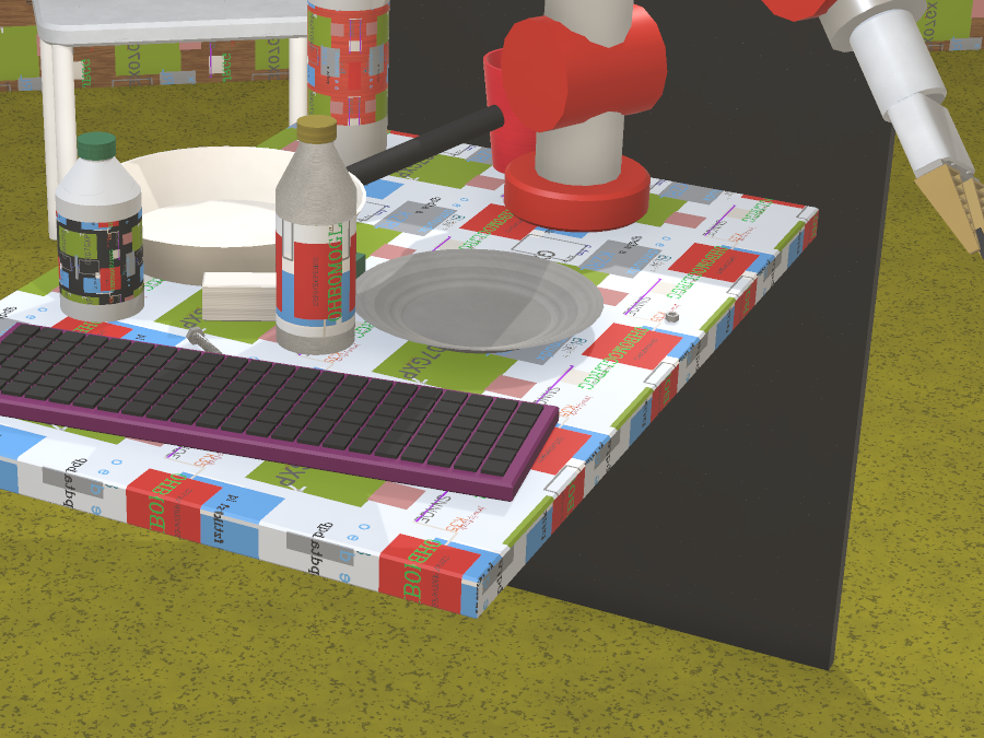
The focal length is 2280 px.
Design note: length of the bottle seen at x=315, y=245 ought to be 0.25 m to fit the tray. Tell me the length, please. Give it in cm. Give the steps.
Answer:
Distance from the camera: about 172.6 cm
Endpoints: (315, 115), (315, 354)
Span in the image = 354 - 115 = 239 px
True span = distance from the camera * span in the image / focal length = 172.6 * 239 / 2280 = 18.1 cm
